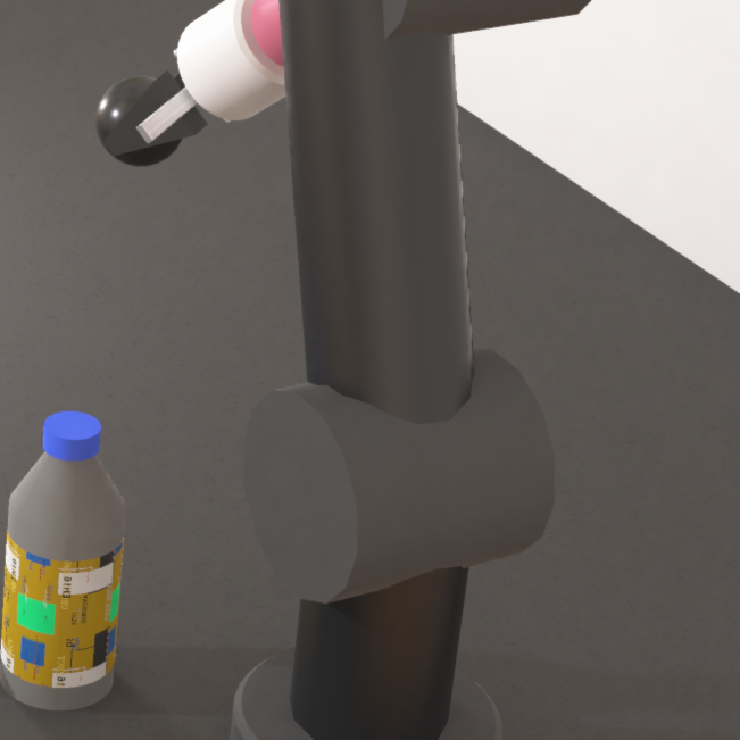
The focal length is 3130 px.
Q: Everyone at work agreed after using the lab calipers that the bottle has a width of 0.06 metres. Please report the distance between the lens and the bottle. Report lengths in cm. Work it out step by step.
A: Physical span = 6.0 cm (given)
Edge pixels: (6, 557), (121, 564)
Apparent span = √((121 - 6)² + (564 - 557)²) = 115 px
Distance = focal length · physical span / apparent span = 3130 · 6.0 / 115 = 163.3 cm
